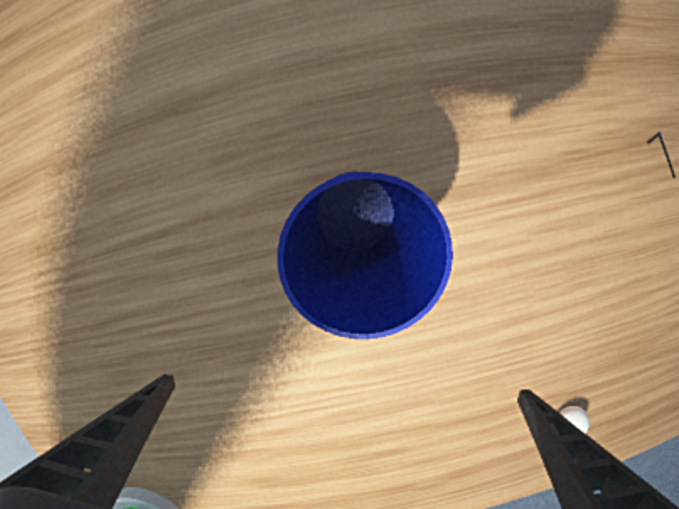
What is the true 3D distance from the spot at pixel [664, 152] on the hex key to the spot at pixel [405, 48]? About 235 millimeters
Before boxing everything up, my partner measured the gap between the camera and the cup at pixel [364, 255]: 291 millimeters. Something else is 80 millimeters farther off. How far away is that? 371 millimeters
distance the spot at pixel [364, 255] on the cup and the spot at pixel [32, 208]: About 273 millimeters
